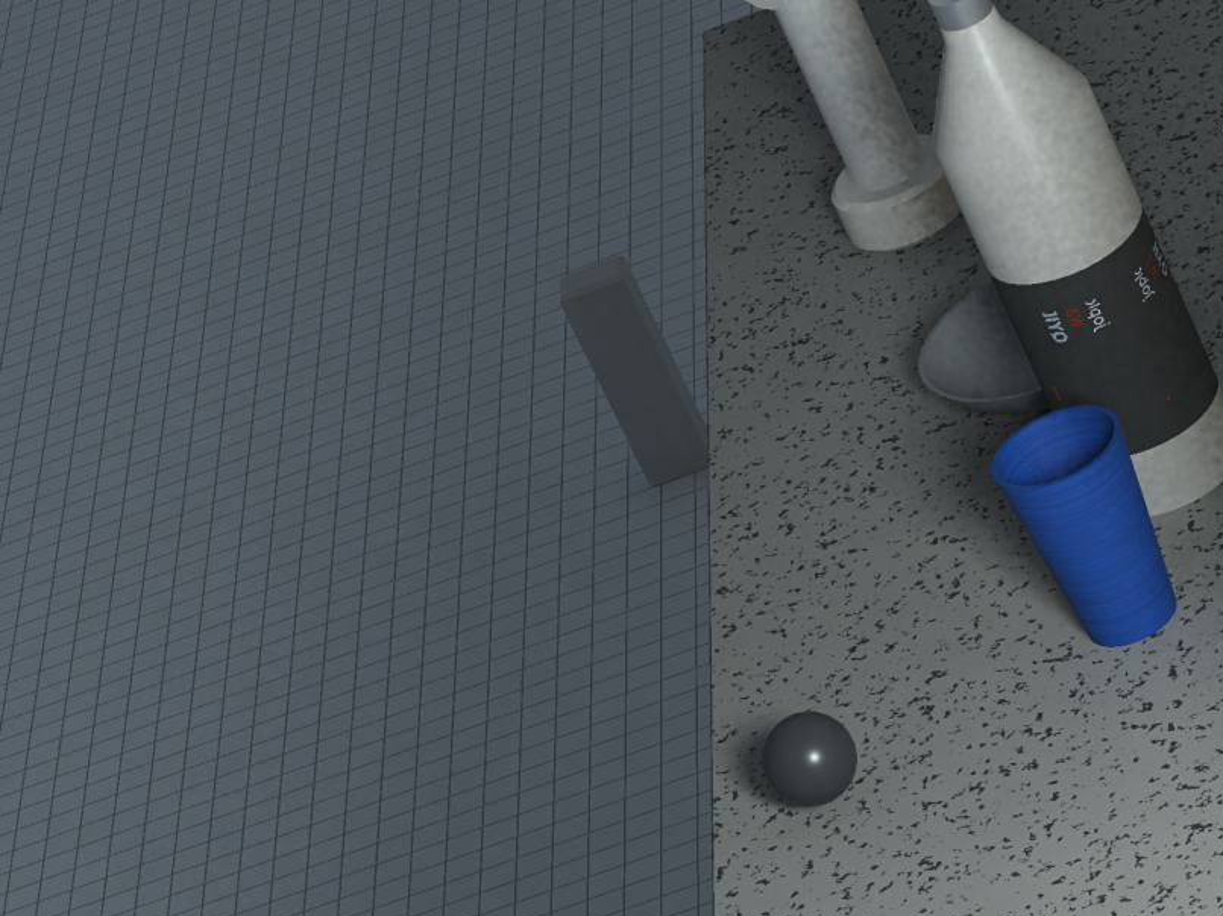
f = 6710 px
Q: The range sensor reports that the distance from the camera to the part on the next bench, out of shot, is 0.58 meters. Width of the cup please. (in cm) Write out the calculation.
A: Depth ~ 344.2 cm
Edges: (1041, 558), (1143, 497)
Size in the image = sqrt((1143 - 1041)**2 + (558 - 497)**2) = 119 px
Actual size = depth * size in the image / focal length = 344.2 * 119 / 6710 = 6.1 cm
